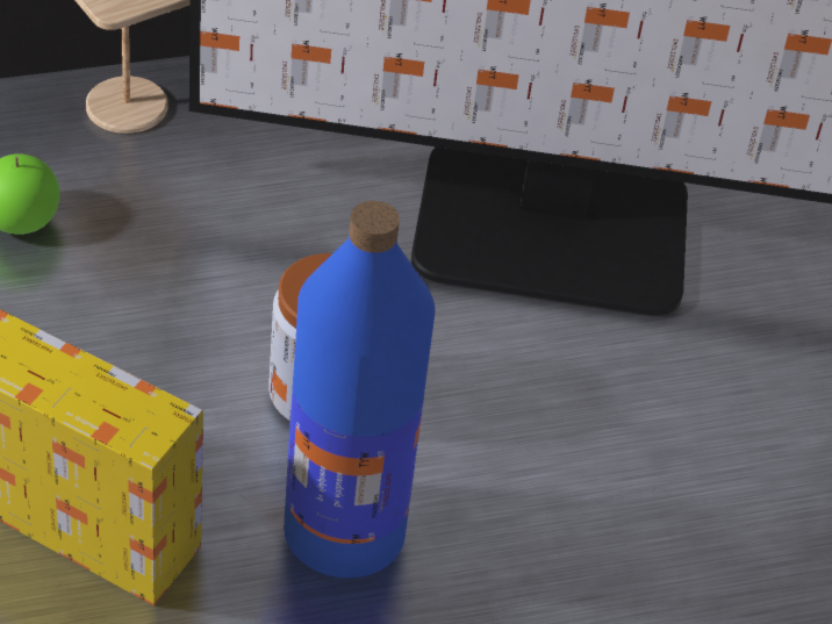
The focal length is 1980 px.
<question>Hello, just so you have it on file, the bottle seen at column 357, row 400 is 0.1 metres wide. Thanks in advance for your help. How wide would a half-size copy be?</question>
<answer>0.05 metres</answer>
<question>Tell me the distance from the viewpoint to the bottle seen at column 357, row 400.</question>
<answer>1.5 metres</answer>
